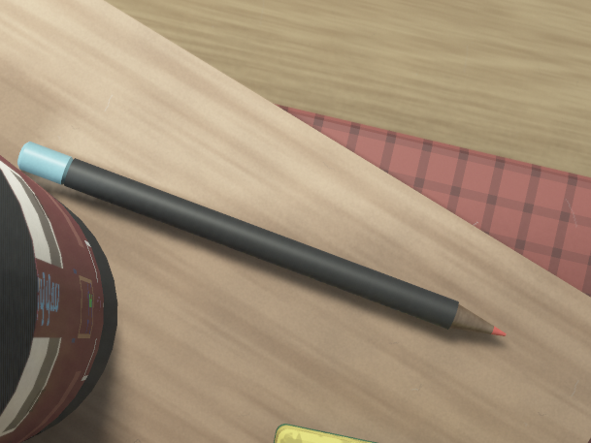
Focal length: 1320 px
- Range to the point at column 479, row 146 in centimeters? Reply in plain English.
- The camera is separated from the point at column 479, row 146 by 121.3 centimeters.
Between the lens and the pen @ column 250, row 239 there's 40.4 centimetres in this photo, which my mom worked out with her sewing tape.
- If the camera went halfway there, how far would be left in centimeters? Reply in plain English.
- That comes to 20.2 centimeters.
